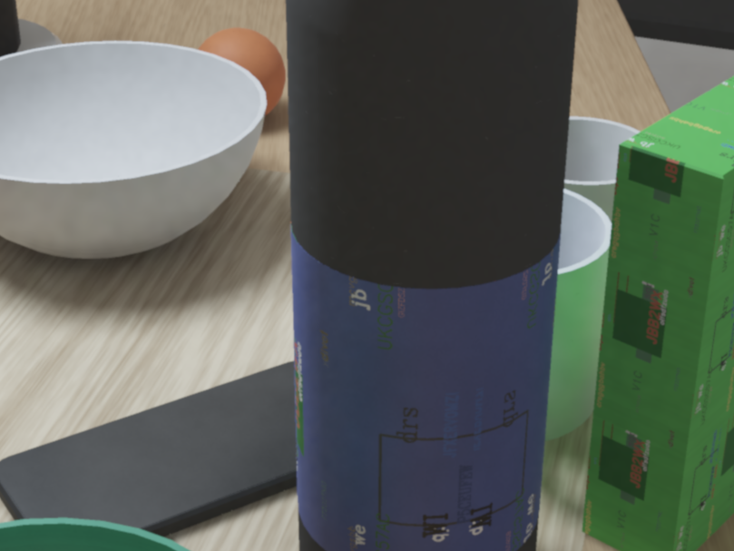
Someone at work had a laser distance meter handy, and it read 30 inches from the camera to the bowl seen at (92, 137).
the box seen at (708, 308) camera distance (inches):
17.9
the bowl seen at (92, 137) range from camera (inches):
30
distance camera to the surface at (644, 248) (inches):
18.1
